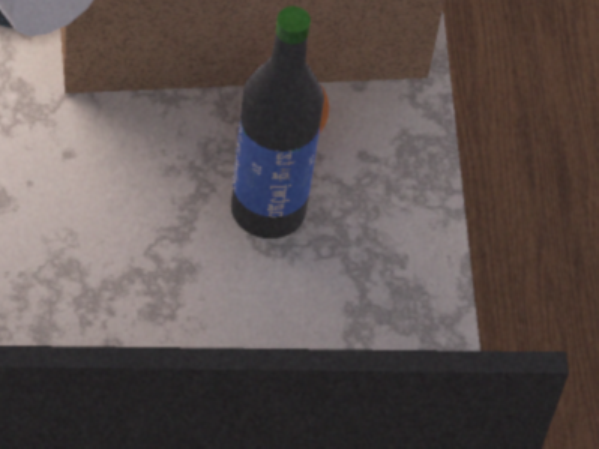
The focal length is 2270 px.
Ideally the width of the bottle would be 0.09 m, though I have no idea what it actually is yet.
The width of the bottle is 0.07 m.
